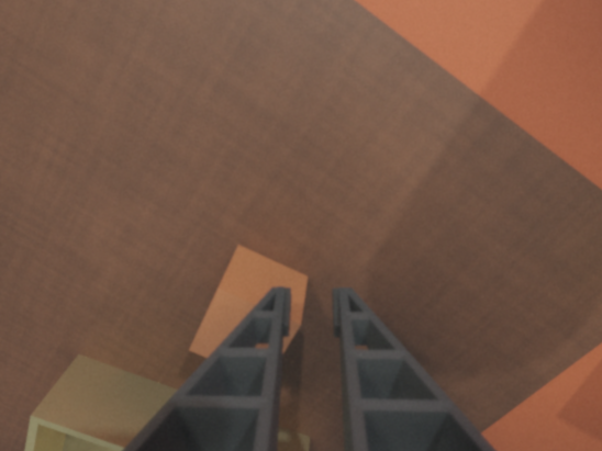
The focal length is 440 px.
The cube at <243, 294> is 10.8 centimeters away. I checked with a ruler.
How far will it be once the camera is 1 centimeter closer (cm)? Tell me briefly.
It works out to 9.8 centimeters.
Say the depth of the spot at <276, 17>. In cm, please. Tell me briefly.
The depth of the spot at <276, 17> is 9.9 centimeters.
